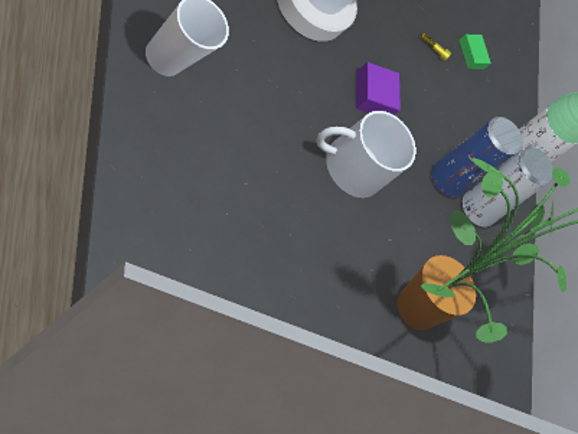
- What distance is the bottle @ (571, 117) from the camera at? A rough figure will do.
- The range from the camera to the bottle @ (571, 117) is 4.7 m.
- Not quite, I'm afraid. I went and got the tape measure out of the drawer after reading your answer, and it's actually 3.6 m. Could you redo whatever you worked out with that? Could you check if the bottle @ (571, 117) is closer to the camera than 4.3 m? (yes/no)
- Yes
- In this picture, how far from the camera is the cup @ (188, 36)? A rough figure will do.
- Seen from the camera, the cup @ (188, 36) lies at a depth of 3.4 m.
